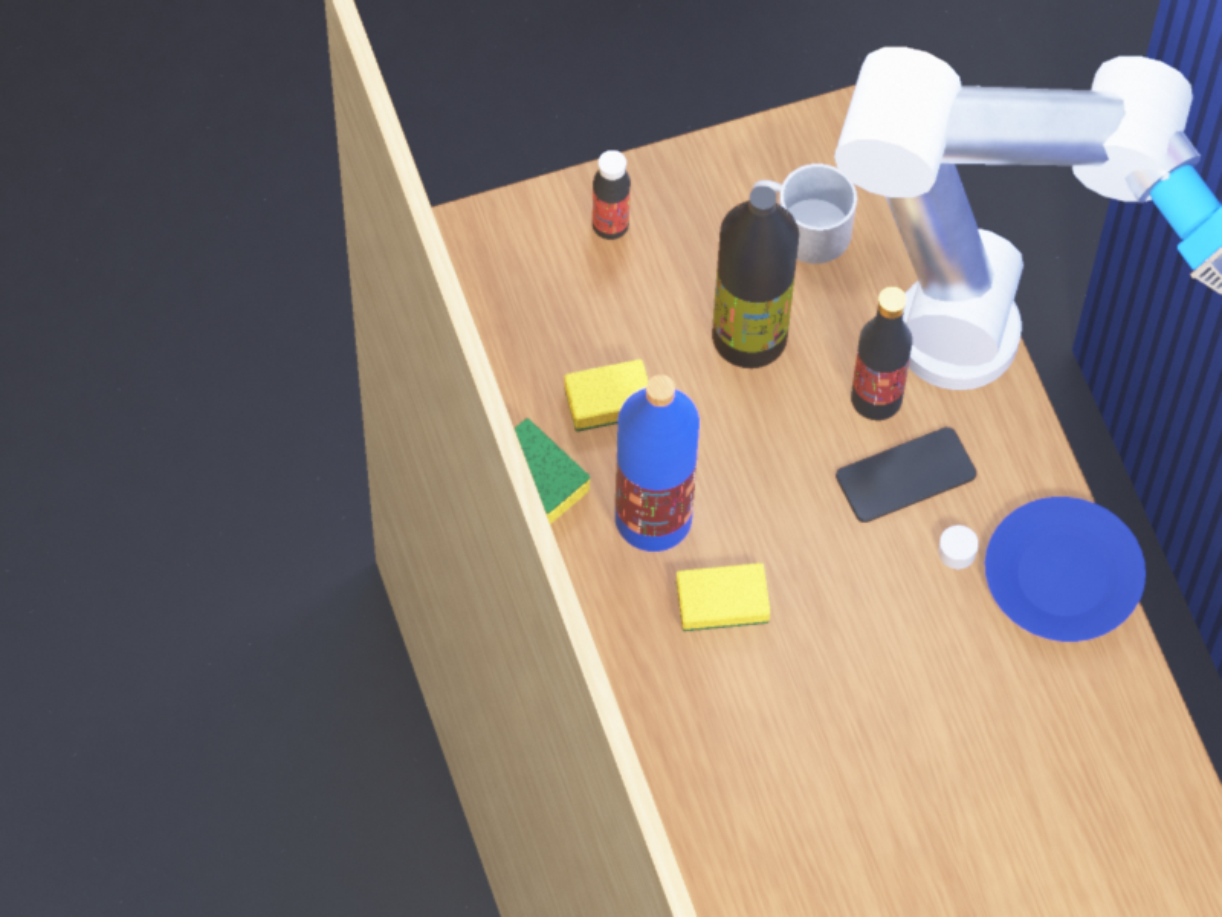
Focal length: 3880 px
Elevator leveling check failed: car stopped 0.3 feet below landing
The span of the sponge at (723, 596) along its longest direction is 0.3 feet.
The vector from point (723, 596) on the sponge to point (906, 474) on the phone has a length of 0.9 feet.
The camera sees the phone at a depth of 14.4 feet.
